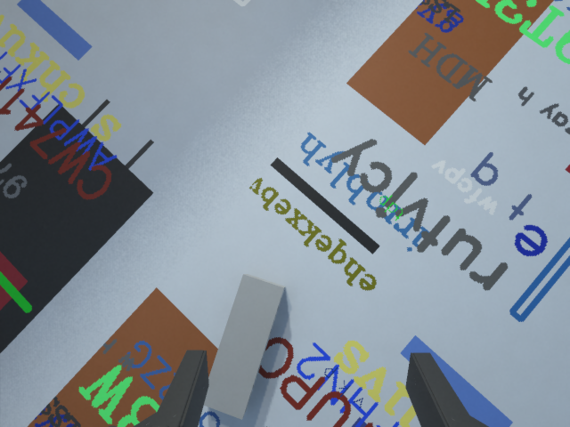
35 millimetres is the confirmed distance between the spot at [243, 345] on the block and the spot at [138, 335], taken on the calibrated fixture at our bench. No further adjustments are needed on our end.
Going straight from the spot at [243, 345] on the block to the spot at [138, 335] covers 35 millimetres.
